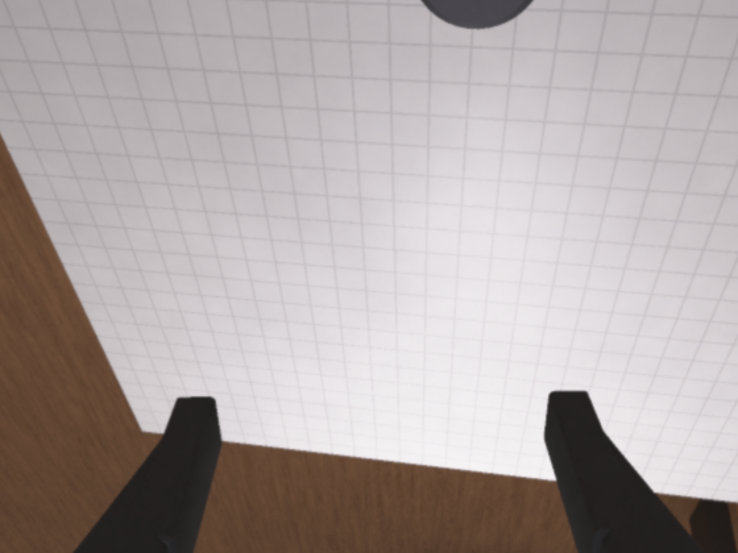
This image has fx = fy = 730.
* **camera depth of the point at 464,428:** 29.1 inches
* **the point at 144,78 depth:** 19.7 inches
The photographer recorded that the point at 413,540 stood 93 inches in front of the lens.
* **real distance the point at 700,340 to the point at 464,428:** 9.8 inches
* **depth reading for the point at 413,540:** 93 inches
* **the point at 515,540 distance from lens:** 88.5 inches
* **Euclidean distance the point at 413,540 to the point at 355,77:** 84.1 inches
